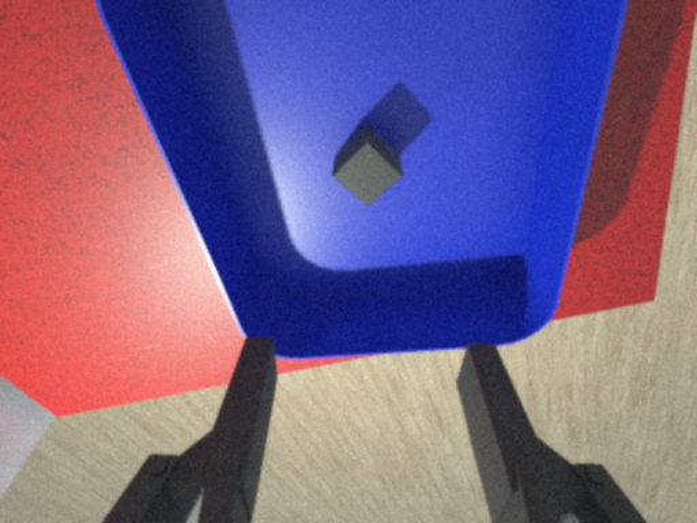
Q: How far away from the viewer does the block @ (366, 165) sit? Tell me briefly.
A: 252 mm, roughly.
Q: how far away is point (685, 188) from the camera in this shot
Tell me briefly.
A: That's 1048 mm.
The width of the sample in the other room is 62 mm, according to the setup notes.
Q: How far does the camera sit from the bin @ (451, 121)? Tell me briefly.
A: Looks like 266 mm.
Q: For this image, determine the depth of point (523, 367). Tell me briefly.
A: Maybe 1504 mm.
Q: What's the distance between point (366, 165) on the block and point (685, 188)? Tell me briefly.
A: roughly 1183 mm
